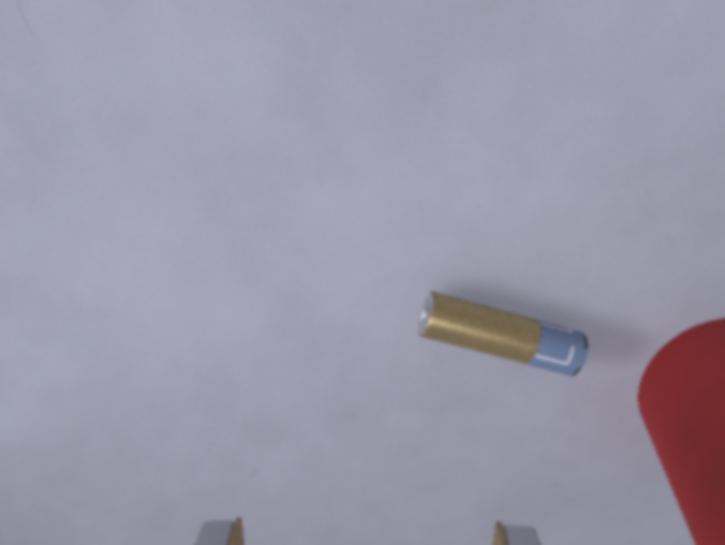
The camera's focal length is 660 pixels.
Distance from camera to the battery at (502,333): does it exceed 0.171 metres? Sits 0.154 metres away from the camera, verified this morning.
nope
